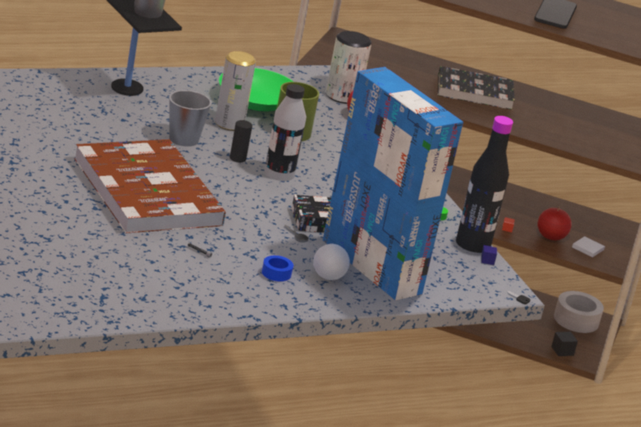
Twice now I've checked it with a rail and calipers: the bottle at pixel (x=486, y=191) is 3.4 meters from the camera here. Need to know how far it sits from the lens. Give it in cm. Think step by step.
Depth = 340.0 cm (from the question)
Answer: 340.0 cm
